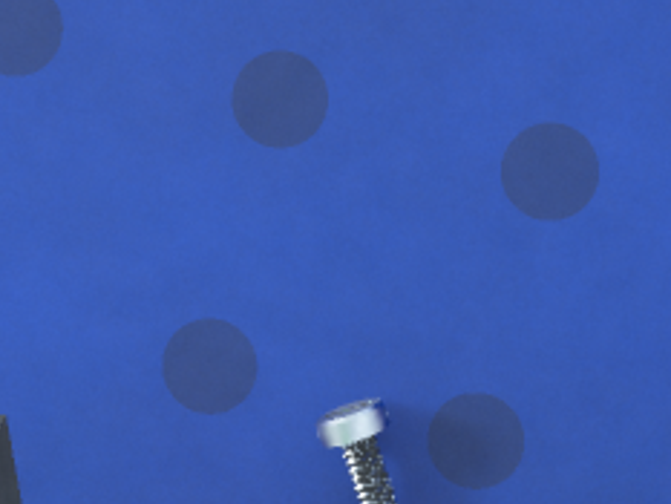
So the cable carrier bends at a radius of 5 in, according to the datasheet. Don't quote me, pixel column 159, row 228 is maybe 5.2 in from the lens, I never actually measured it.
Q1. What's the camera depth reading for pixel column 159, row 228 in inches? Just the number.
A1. 4.5

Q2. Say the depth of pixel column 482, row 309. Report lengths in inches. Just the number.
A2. 4.3

